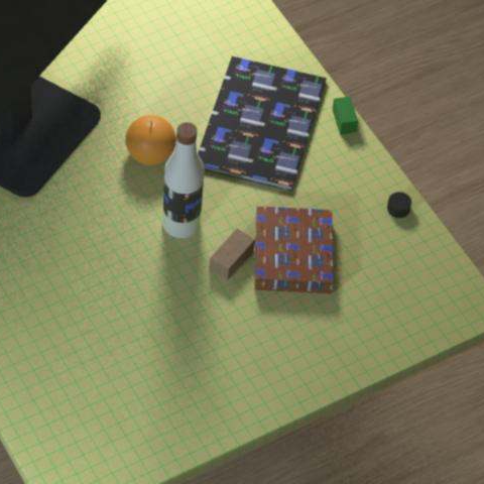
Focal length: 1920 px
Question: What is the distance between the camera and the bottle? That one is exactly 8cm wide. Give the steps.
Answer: Real size ≈ 8.0 cm (your figure)
Edge pixels: (164, 179), (203, 181)
Size in pixels = sqrt((203 - 164)^2 + (181 - 179)^2) = 39 px
Distance = focal length * real size / size in pixels = 1920 * 8.0 / 39 = 393.8 cm
